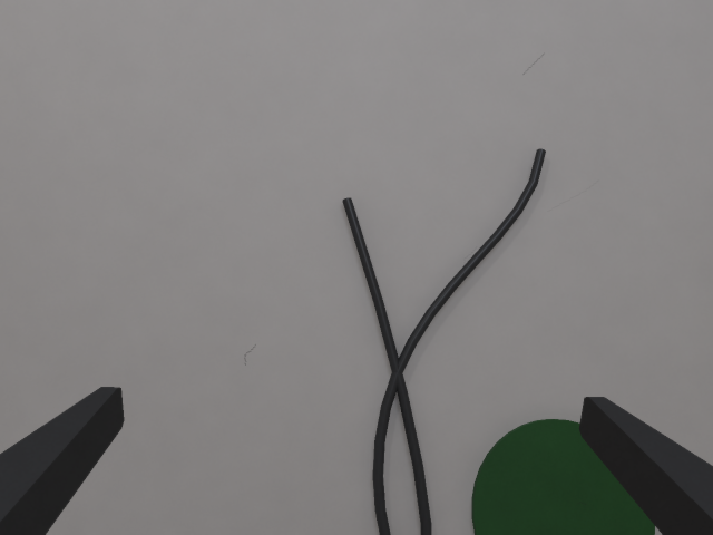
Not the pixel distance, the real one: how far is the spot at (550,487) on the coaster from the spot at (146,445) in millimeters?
About 218 mm.
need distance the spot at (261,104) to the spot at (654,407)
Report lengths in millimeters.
About 294 mm.
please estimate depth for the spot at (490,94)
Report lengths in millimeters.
About 329 mm.
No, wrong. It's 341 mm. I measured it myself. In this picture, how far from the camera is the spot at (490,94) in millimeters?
341 mm.
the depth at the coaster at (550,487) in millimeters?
About 281 mm.
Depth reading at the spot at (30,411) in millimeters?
About 274 mm.
